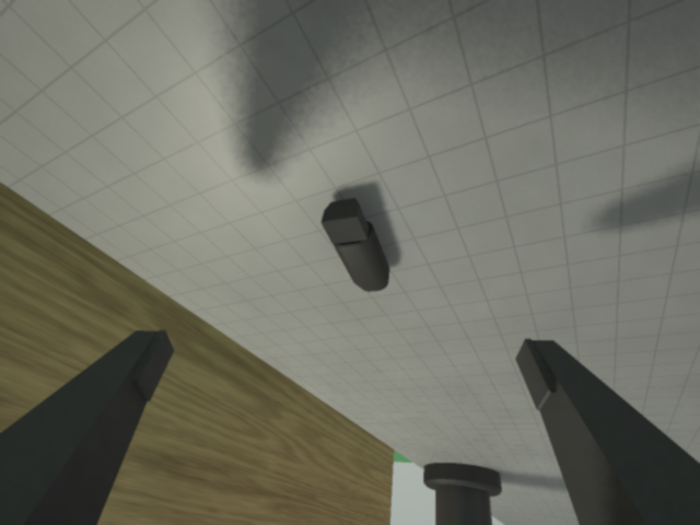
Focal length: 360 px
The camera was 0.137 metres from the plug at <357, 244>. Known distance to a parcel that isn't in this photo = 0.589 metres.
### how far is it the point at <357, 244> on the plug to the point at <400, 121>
about 0.046 metres

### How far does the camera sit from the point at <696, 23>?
about 0.083 metres

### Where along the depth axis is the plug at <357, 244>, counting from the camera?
0.137 metres

